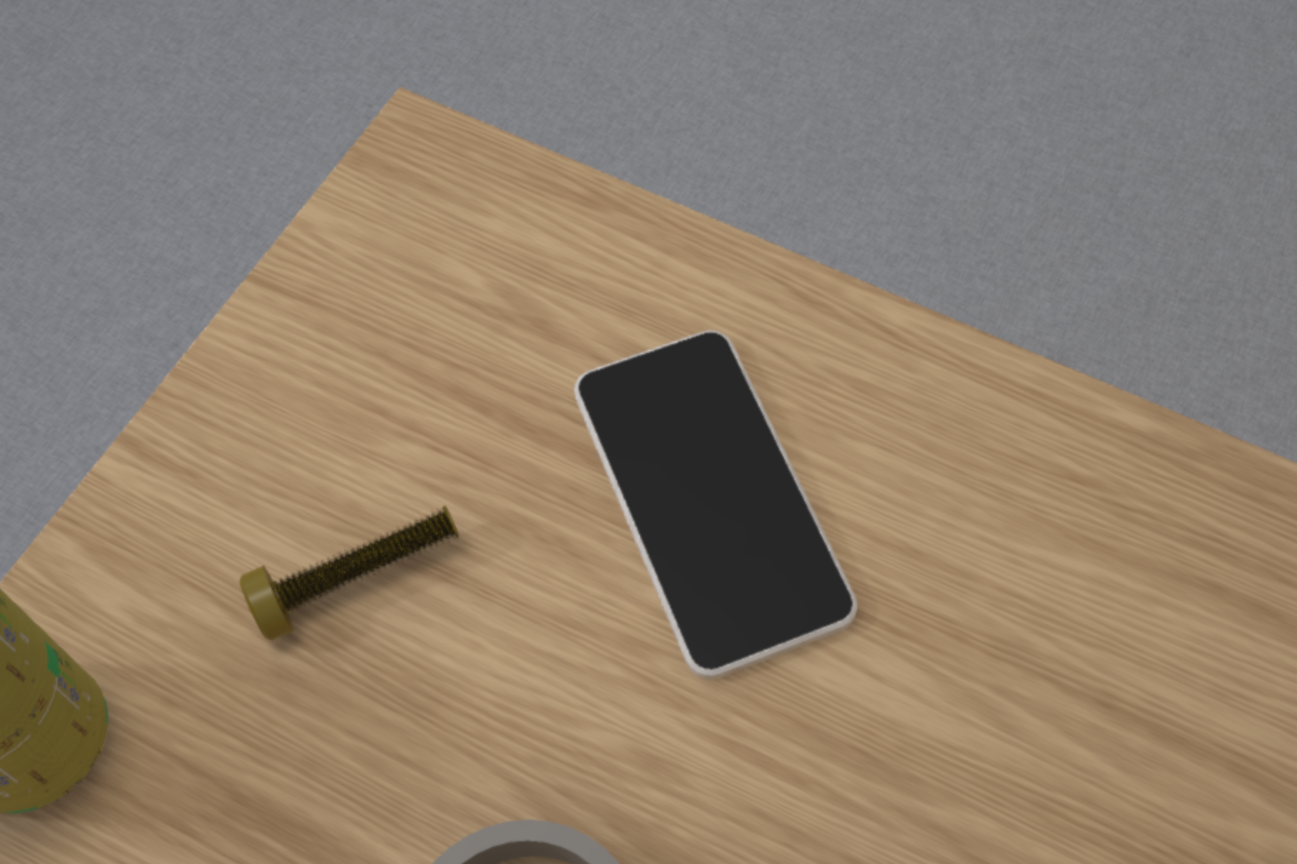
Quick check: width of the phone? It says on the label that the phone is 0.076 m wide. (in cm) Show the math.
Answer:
Physical span = 7.6 cm (given)
Answer: 7.6 cm
